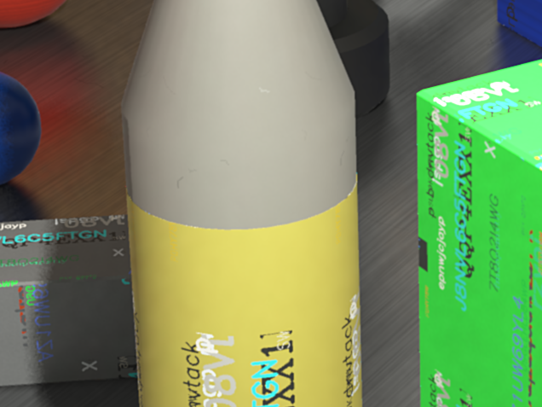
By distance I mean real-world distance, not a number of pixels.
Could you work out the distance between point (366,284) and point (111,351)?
4 inches

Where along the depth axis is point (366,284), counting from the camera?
35 inches

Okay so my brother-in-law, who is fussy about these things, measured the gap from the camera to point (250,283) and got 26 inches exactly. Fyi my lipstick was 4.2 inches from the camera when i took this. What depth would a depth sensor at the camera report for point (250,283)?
26 inches

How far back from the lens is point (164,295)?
26 inches

